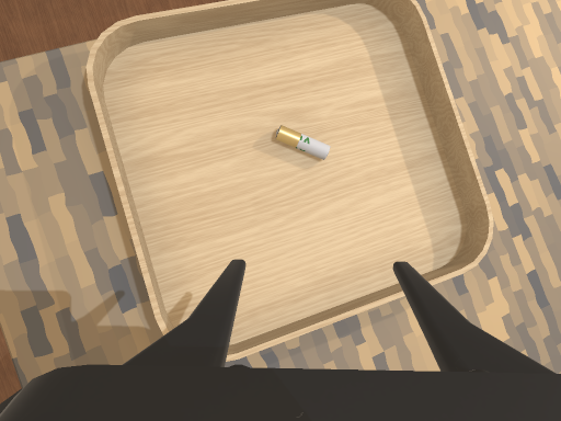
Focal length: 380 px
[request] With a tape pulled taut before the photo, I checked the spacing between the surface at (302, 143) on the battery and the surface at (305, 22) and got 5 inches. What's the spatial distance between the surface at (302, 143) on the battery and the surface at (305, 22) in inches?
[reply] 5 inches
